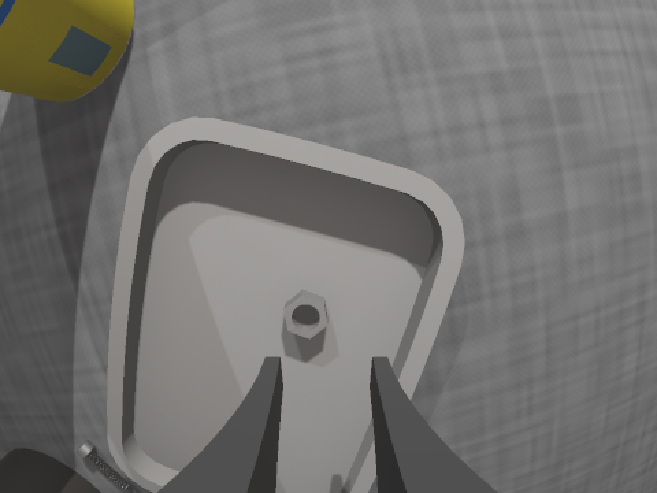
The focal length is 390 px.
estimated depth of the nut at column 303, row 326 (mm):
125
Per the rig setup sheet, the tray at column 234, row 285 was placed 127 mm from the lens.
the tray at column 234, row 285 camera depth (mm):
127
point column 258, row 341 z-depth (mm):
131
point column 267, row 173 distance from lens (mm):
120
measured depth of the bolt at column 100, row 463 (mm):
140
